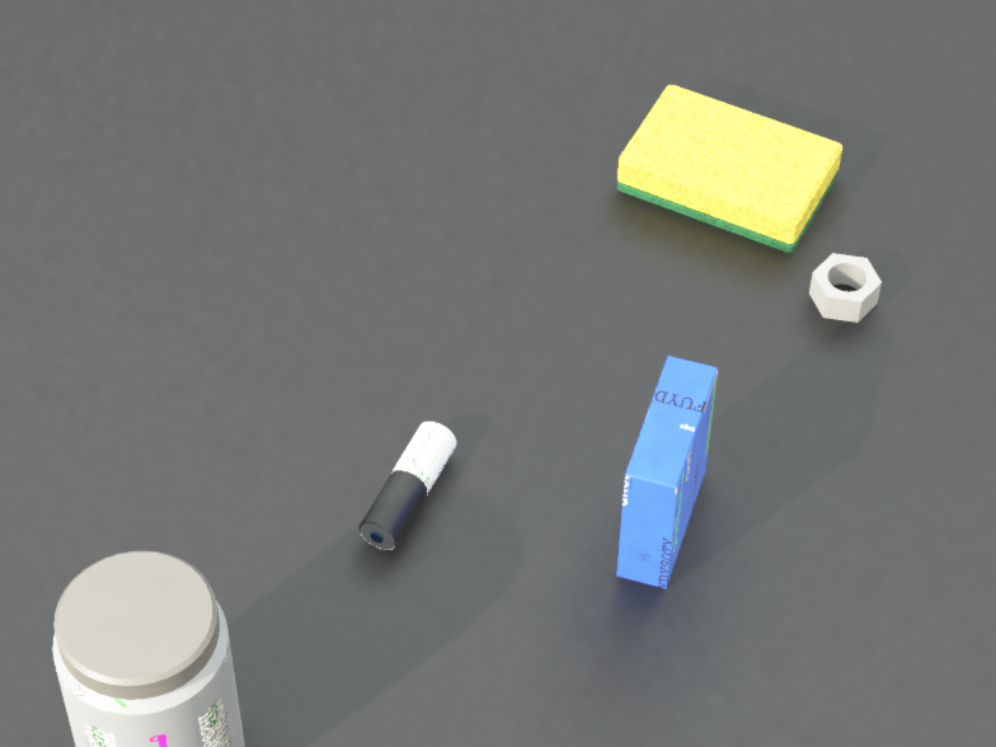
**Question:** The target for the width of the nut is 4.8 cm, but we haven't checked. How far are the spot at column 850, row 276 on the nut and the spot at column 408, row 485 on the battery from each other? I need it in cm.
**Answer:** 28.1

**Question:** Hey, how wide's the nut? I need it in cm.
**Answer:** 3.6

